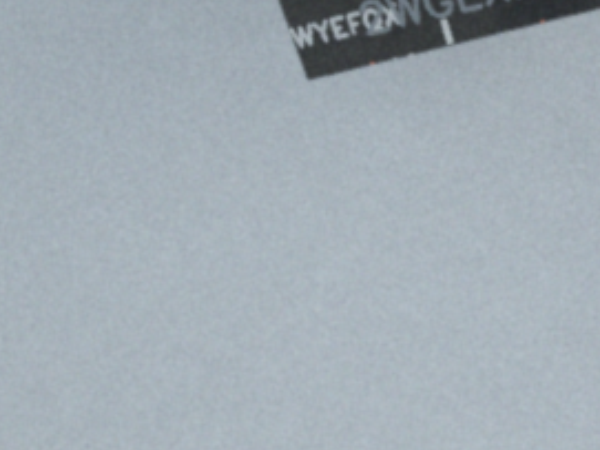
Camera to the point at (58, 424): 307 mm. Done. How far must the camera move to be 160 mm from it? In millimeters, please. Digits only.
147
